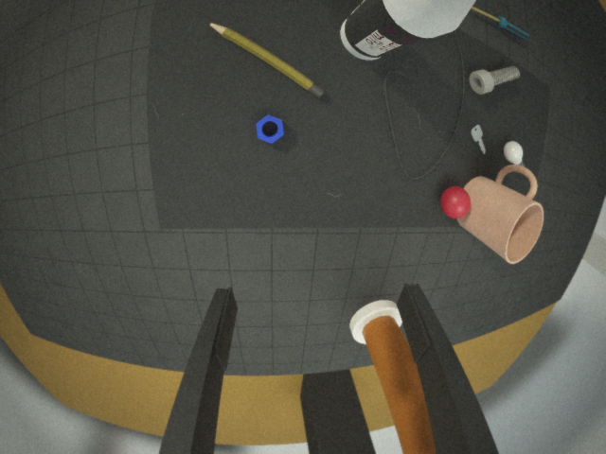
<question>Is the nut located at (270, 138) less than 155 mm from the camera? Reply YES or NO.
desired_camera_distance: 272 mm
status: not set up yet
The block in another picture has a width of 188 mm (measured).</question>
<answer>NO</answer>
